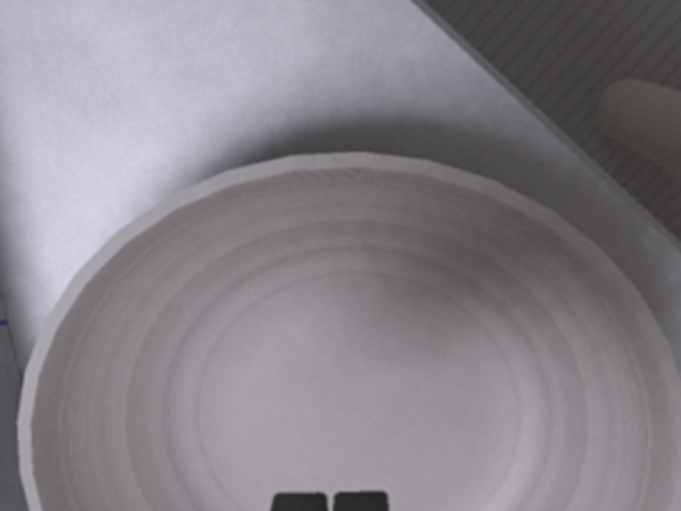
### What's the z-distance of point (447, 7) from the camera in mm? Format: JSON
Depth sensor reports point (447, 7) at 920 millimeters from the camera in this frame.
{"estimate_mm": 920}

